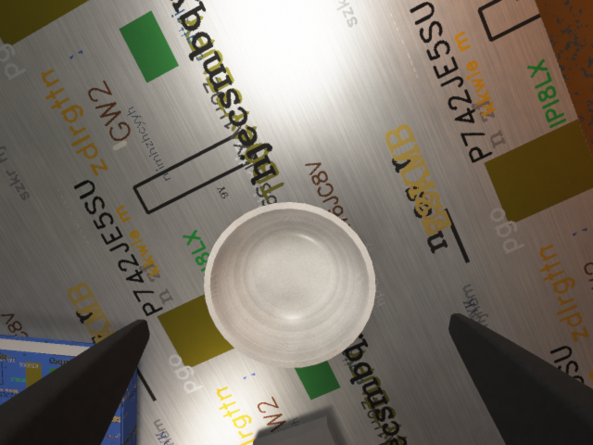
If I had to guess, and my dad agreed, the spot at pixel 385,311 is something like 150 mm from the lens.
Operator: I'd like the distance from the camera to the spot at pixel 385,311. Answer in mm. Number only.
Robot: 173
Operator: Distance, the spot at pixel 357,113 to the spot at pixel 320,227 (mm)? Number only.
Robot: 65
